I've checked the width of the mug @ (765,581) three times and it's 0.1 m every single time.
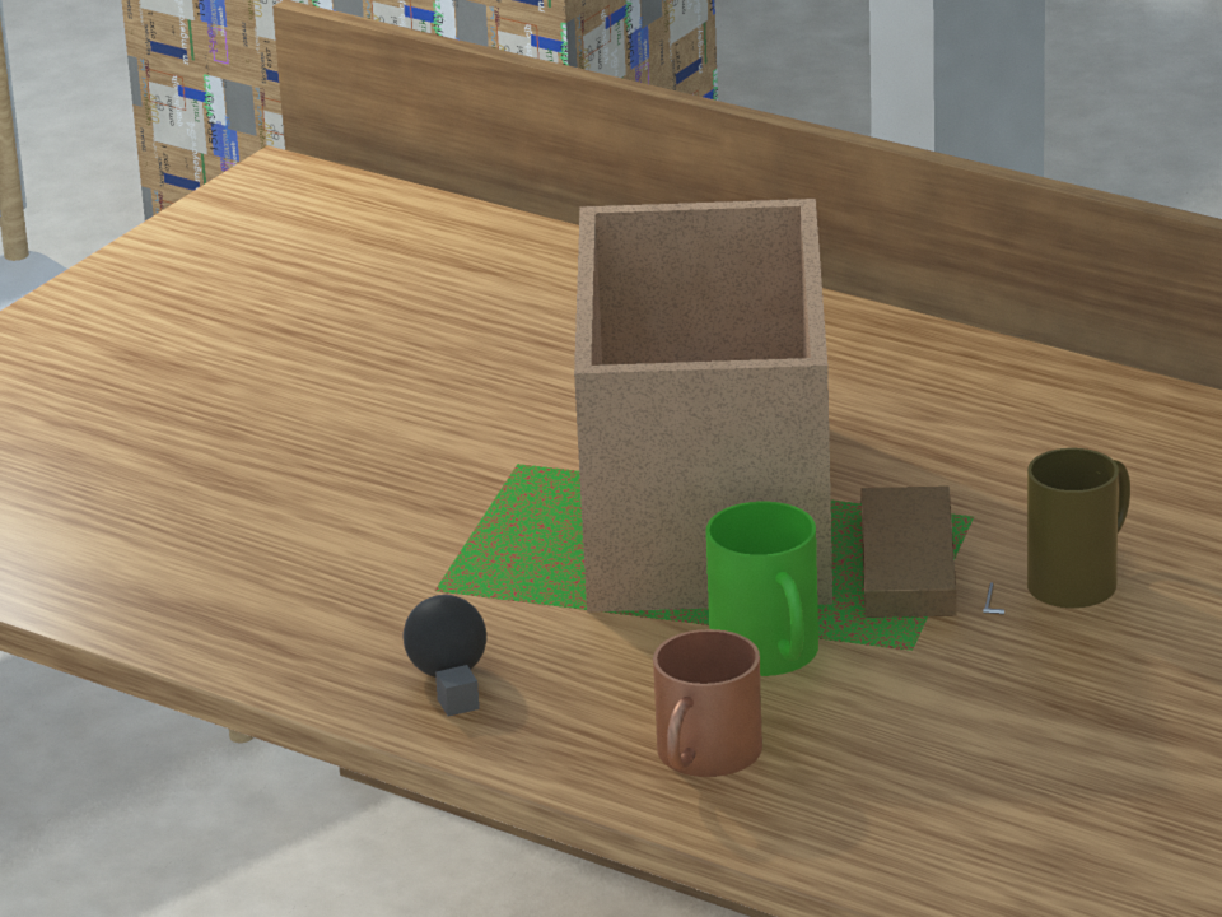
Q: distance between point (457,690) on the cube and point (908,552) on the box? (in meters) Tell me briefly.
Straight line: 0.48 m.
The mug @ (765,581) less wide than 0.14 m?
yes
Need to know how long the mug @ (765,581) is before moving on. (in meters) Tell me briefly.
0.16 m.
